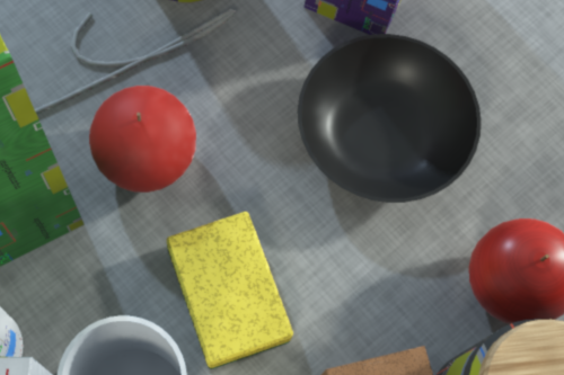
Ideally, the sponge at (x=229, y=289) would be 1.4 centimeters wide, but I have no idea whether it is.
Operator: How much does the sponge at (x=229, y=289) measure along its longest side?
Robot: Along its longest axis, the sponge at (x=229, y=289) measures 9.9 centimeters.
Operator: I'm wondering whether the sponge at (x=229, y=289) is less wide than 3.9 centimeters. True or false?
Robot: False.
